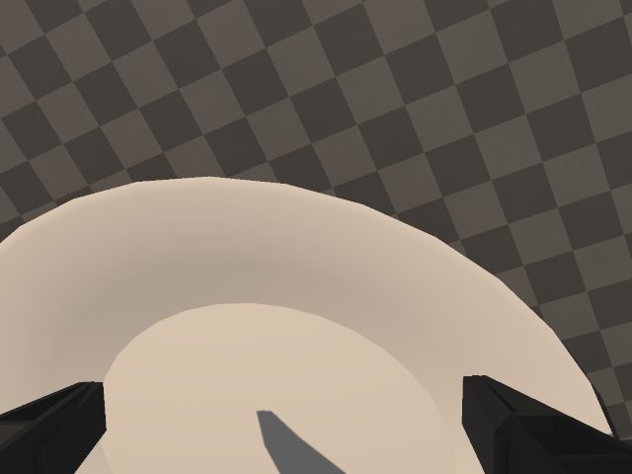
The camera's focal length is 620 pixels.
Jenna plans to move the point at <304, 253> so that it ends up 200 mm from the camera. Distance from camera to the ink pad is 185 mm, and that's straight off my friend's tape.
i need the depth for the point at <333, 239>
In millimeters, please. 157 mm
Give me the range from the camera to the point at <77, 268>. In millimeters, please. 179 mm
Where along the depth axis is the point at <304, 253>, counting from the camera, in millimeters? 165 mm
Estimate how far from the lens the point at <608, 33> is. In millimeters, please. 140 mm
